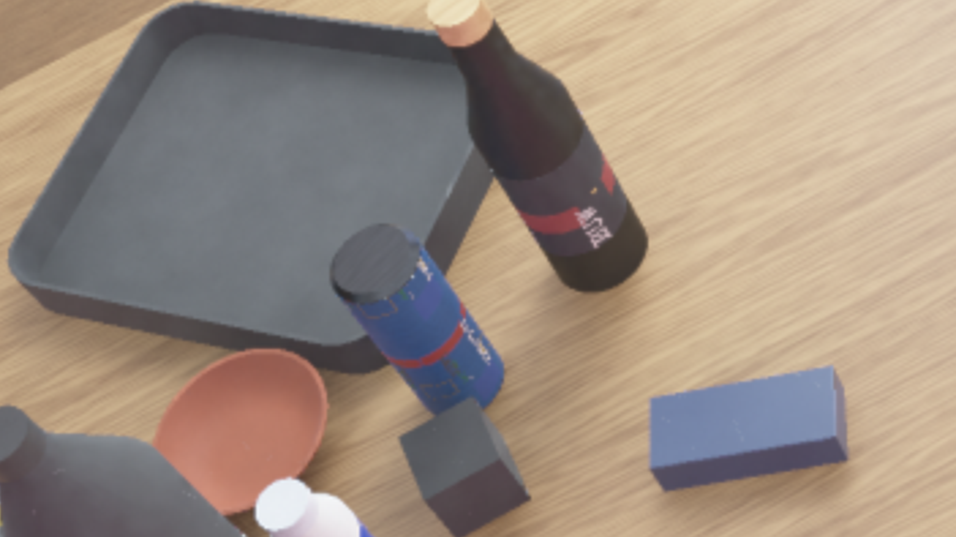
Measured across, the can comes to 0.05 m.
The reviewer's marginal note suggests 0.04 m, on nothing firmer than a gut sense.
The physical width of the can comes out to 0.05 m.
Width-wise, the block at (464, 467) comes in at 0.05 m.
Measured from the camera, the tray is 1.46 m away.
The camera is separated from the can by 1.23 m.
